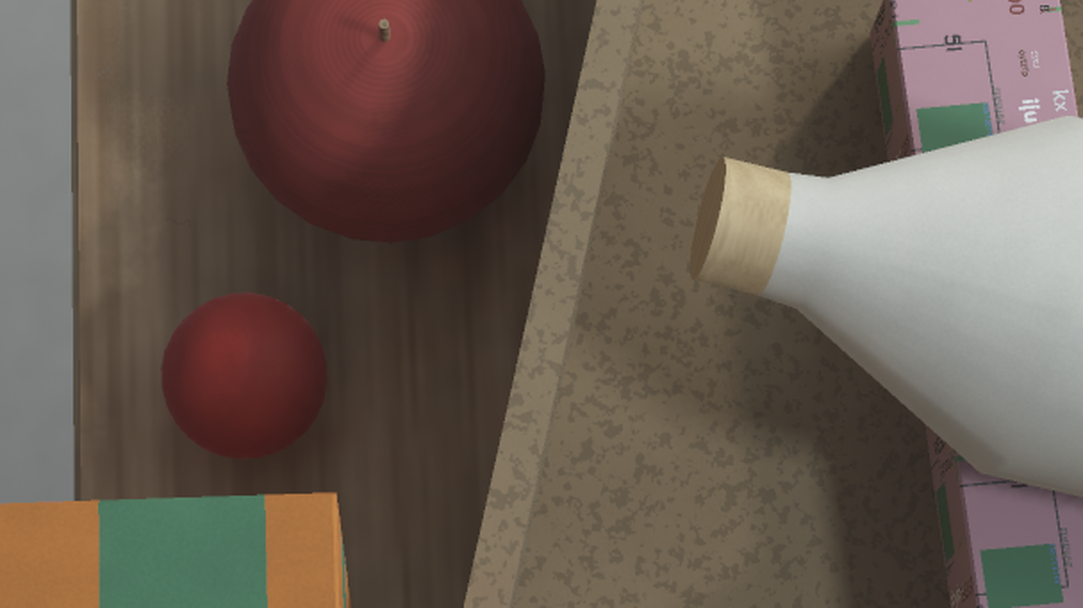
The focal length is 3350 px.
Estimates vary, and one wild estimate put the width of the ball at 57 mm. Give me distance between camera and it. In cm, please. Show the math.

Actual size ~ 4.2 cm
Edge pixels: (161, 375), (325, 375)
Apparent size = 325 - 161 = 164 px
Distance = focal length * actual size / apparent size = 3350 * 4.2 / 164 = 85.8 cm
